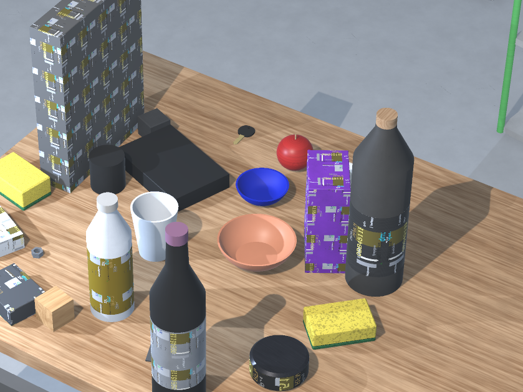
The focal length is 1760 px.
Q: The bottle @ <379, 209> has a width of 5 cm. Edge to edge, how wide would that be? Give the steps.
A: True size ≈ 5.0 cm (your figure)
So the width is 5.0 cm.
